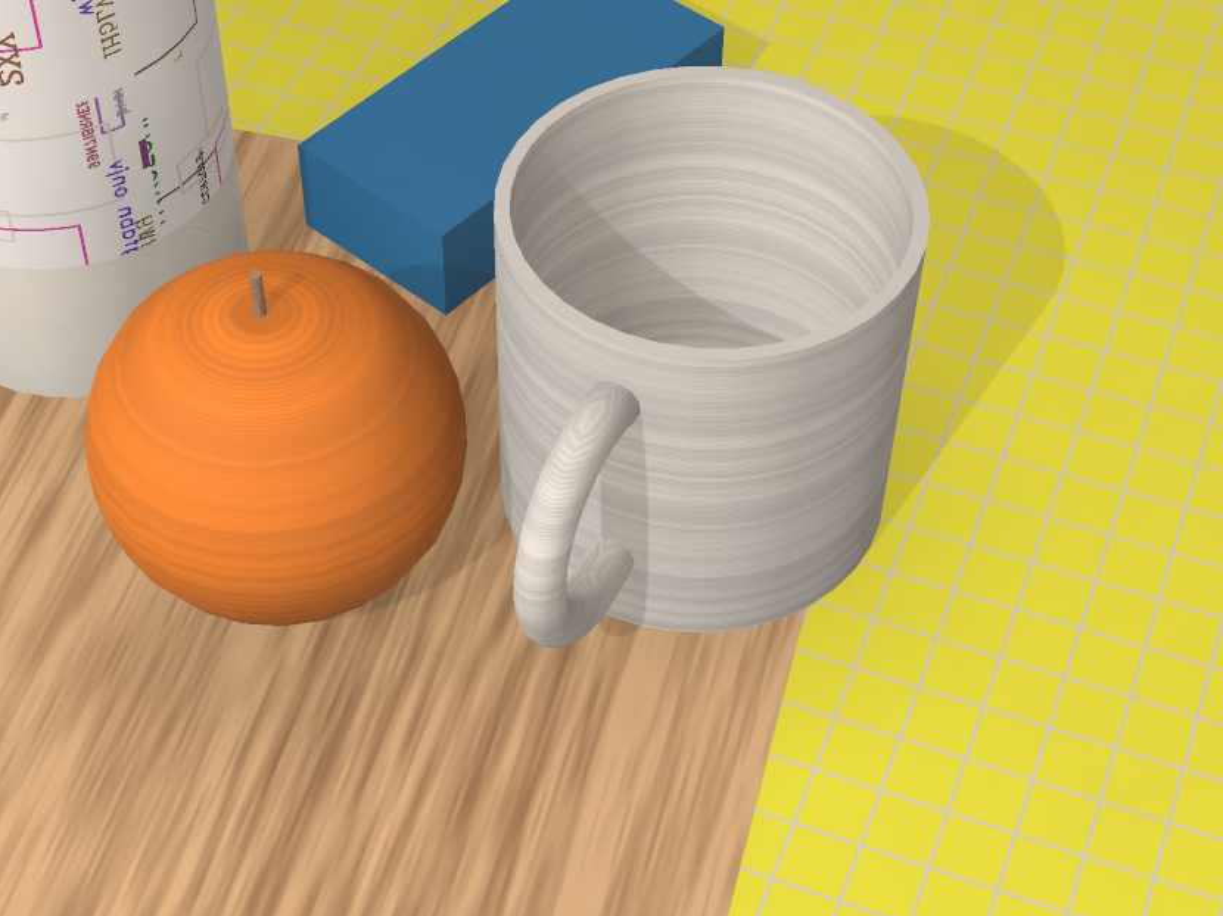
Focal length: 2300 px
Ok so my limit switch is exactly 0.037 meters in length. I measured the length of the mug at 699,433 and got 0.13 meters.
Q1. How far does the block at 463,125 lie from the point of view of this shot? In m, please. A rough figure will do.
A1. roughly 0.61 meters

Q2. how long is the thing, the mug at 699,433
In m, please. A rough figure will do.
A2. 0.13 meters

